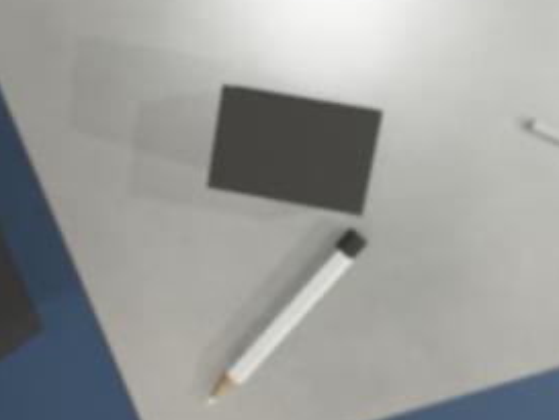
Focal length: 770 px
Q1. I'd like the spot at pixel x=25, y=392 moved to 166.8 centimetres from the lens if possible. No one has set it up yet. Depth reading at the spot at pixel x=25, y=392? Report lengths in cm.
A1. 102.2

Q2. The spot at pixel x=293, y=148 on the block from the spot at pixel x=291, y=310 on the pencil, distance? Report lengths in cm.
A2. 7.2

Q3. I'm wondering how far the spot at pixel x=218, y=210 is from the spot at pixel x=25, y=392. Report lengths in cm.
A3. 82.2

